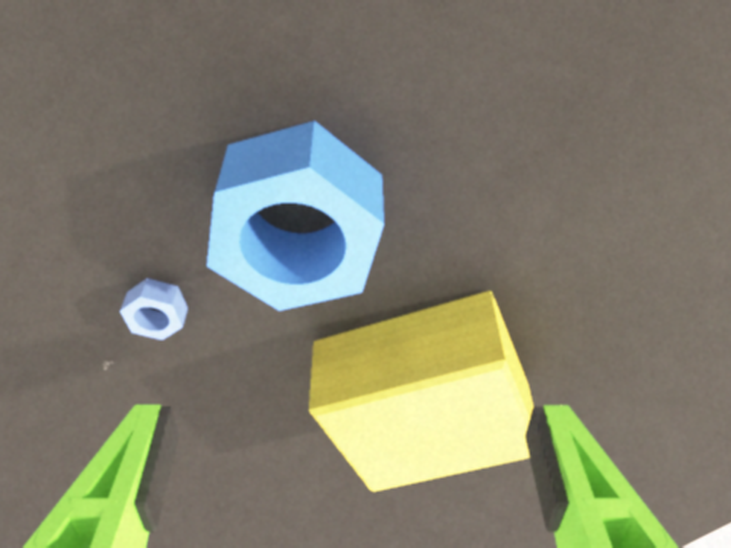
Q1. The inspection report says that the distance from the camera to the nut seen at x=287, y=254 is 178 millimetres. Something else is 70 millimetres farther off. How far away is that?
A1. 248 millimetres

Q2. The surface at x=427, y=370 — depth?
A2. Approximately 187 millimetres

